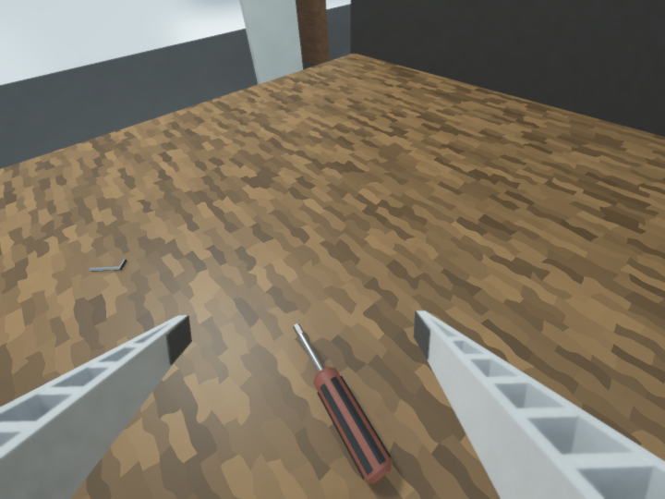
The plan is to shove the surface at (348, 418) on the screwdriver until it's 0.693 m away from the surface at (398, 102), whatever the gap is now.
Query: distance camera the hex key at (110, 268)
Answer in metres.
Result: about 0.301 meters
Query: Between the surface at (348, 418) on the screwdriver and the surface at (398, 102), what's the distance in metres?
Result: about 0.539 meters
